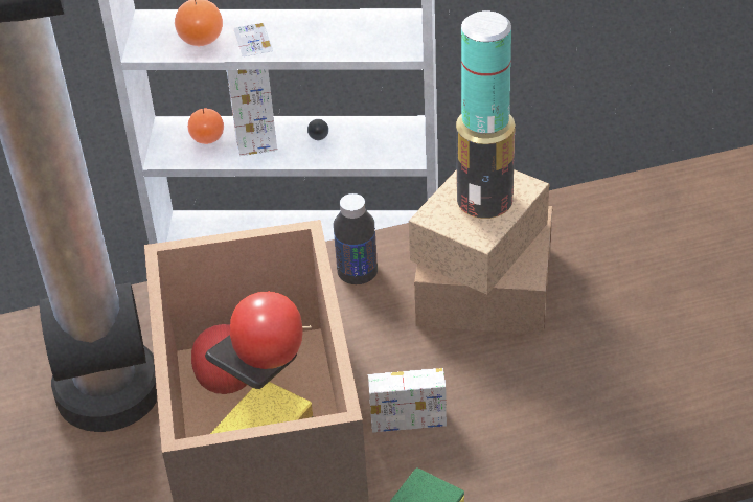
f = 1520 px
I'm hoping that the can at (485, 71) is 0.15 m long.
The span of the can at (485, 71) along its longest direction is 0.14 m.
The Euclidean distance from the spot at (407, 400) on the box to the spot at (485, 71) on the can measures 0.37 m.
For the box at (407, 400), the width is 0.08 m.
